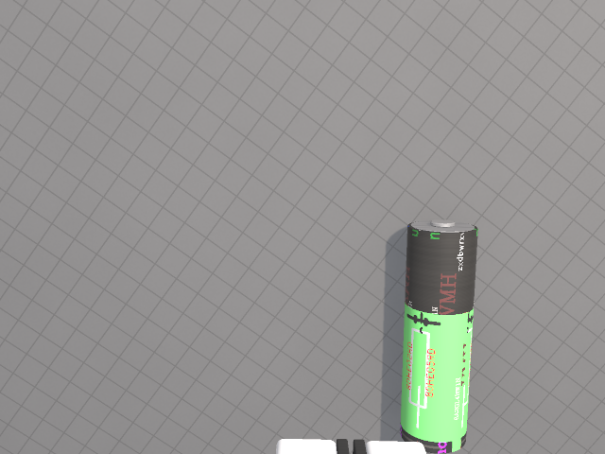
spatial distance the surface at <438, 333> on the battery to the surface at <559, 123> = 0.077m.
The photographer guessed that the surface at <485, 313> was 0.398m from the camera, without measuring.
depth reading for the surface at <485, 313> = 0.194m.
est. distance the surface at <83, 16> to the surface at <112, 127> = 0.033m.
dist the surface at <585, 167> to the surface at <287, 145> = 0.096m.
